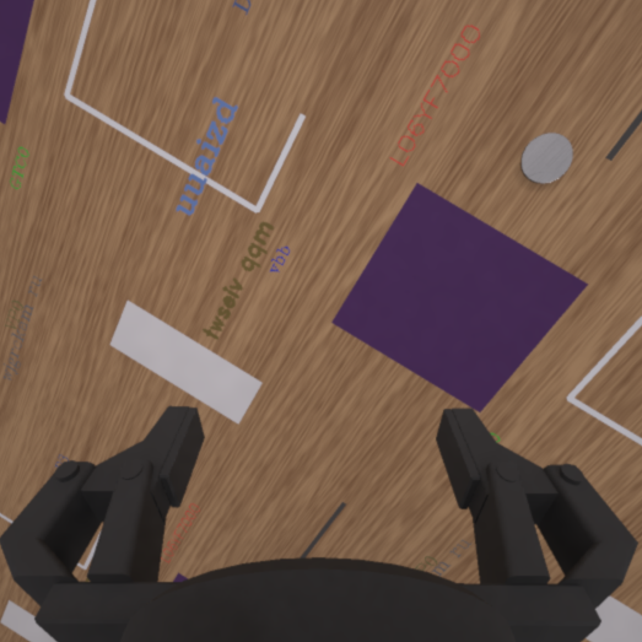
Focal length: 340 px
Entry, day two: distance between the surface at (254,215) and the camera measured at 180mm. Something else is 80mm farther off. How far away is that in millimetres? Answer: 260
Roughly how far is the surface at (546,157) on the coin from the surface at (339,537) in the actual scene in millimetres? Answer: 242
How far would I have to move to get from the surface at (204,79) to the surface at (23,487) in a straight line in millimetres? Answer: 313
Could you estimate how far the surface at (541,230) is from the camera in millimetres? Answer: 159
